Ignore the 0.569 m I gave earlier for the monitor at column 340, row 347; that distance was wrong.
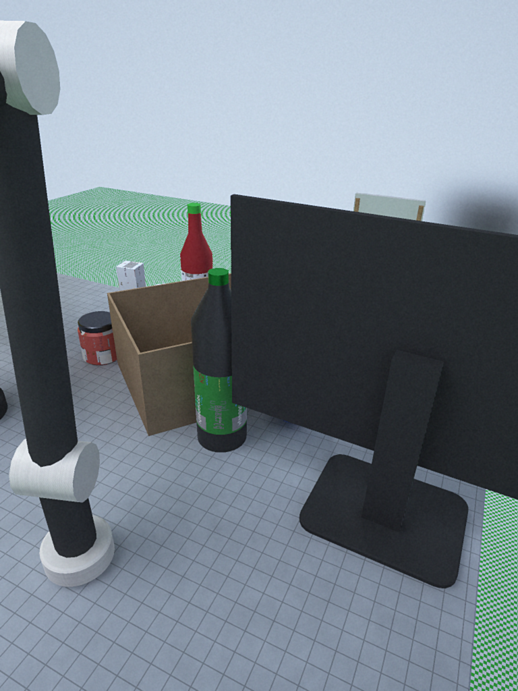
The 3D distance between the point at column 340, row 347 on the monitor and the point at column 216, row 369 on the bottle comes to 0.21 m.
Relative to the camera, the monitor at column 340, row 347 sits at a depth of 0.605 m.
